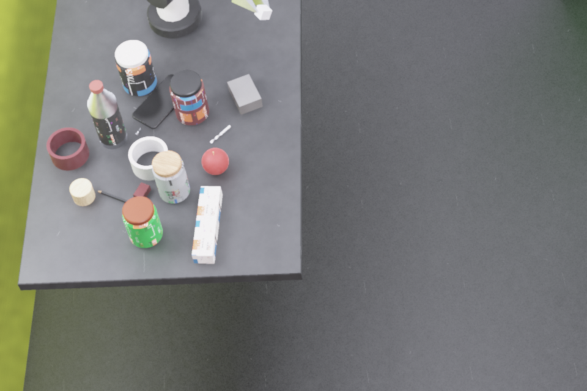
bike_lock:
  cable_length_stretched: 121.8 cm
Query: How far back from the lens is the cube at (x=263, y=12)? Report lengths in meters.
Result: 2.89 m
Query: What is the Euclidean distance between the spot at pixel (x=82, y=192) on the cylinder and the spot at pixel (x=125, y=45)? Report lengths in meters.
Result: 0.38 m
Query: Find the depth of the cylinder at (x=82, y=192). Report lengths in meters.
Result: 2.9 m
